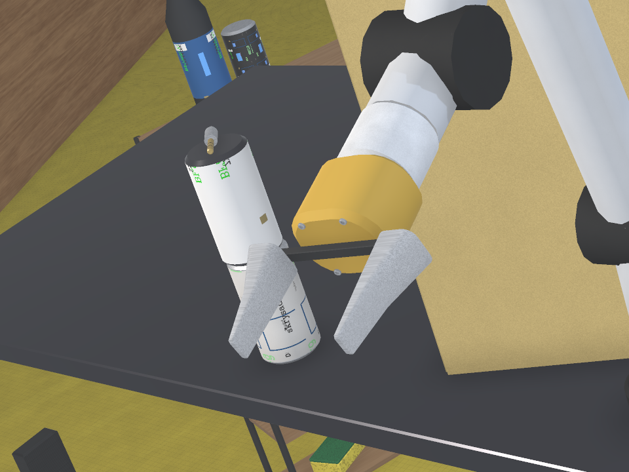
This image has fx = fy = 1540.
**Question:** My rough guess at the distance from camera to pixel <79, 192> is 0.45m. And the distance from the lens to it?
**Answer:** 2.27m

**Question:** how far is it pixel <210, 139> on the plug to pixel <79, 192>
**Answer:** 0.78m

